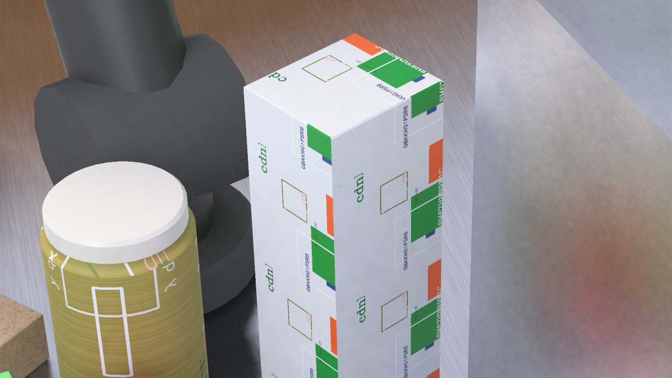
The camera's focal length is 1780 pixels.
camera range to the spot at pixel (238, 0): 142.6 cm
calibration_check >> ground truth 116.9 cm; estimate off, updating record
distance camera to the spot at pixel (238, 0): 116.9 cm
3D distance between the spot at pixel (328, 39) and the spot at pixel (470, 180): 17.7 cm
